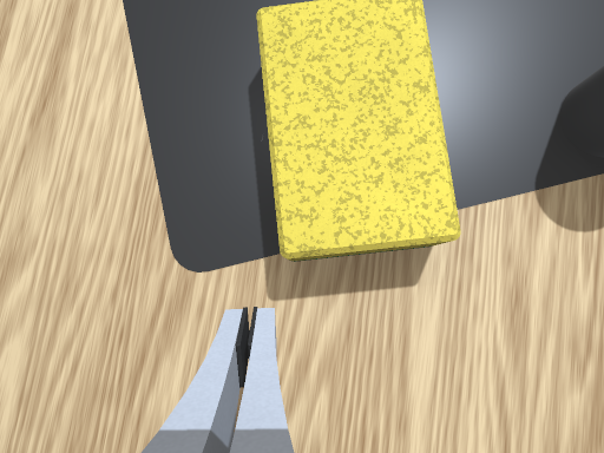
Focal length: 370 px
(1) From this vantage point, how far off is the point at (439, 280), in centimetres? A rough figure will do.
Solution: Roughly 16 centimeters.
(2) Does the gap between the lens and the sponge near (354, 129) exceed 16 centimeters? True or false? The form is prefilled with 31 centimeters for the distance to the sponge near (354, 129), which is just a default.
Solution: False.
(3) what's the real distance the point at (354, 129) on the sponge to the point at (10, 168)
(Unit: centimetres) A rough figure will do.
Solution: Roughly 16 centimeters.
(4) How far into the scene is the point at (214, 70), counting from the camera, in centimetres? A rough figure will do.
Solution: Roughly 17 centimeters.
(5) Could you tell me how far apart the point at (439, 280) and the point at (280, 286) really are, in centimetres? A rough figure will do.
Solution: Roughly 7 centimeters.
